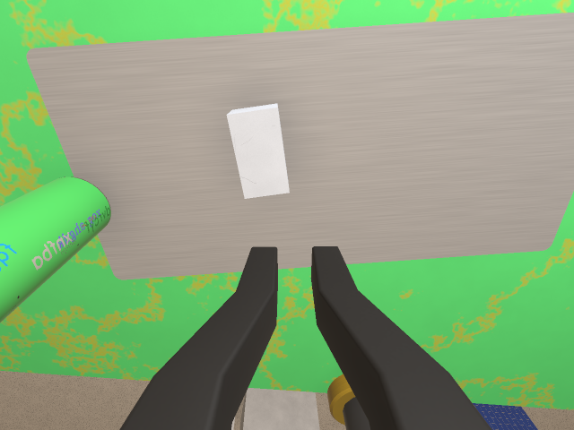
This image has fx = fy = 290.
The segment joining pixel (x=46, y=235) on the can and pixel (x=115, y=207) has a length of 7.4 cm.
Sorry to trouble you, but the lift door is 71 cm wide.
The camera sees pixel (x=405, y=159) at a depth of 24.4 cm.
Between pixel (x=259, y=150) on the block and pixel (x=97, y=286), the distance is 22.6 cm.
